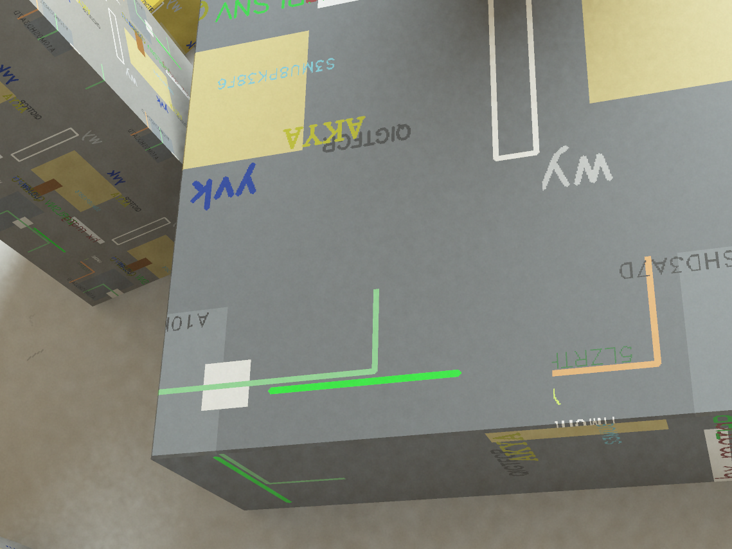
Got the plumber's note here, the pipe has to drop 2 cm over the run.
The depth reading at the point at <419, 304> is 30 cm.
